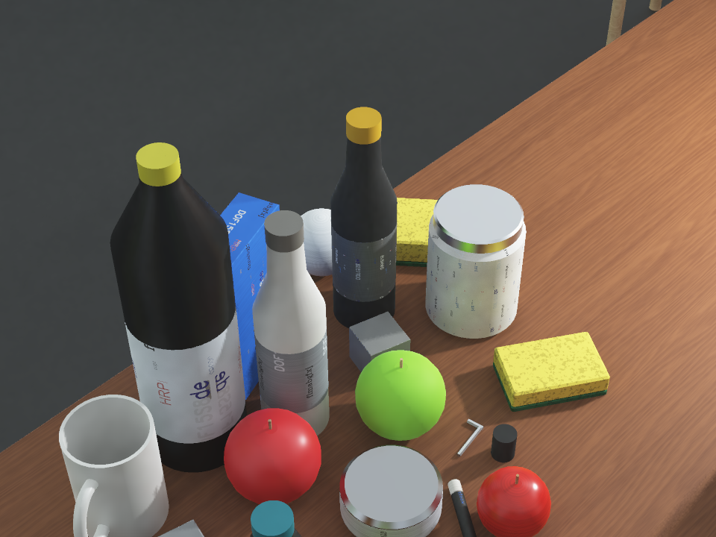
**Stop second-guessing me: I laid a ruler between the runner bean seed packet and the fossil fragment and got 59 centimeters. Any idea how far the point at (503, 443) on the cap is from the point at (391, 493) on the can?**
roughly 11 centimeters

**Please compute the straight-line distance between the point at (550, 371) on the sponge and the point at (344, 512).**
roughly 24 centimeters

